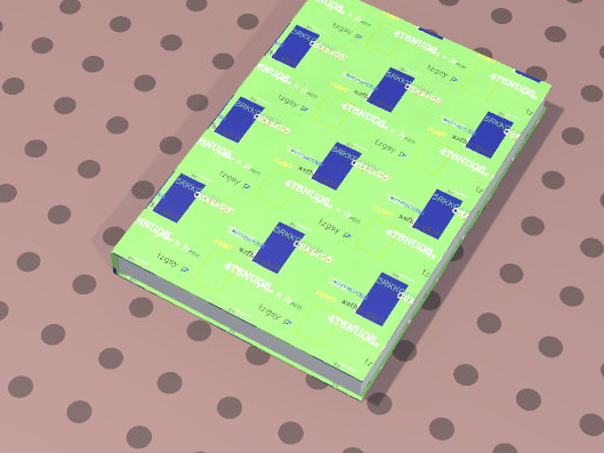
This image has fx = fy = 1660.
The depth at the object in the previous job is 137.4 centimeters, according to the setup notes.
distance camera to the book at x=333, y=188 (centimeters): 79.3
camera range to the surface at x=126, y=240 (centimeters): 77.4
